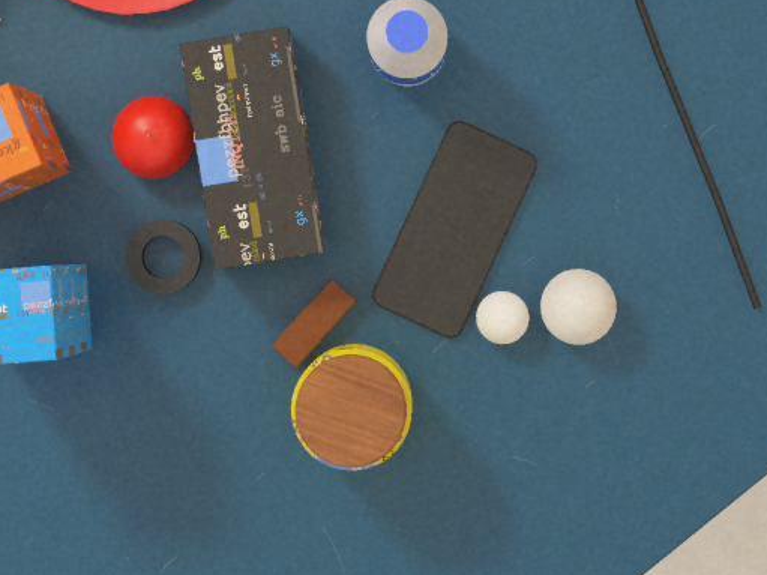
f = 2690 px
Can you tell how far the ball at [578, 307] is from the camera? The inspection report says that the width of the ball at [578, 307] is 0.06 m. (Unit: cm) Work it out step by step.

Physical size ~ 6.0 cm (as stated)
Edges: (551, 279), (604, 333)
Size in pixels = sqrt((604 - 551)**2 + (333 - 279)**2) = 76 px
Depth = focal length * physical size / size in pixels = 2690 * 6.0 / 76 = 212.4 cm
